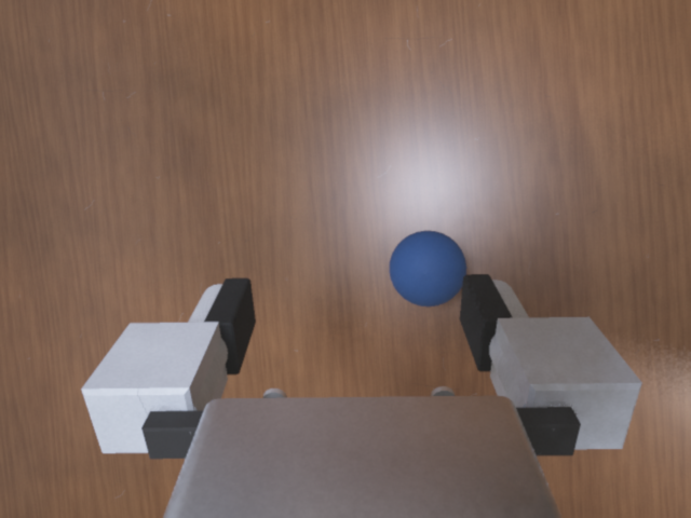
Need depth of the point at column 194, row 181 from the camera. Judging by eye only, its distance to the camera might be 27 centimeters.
About 32.6 centimeters from the camera.
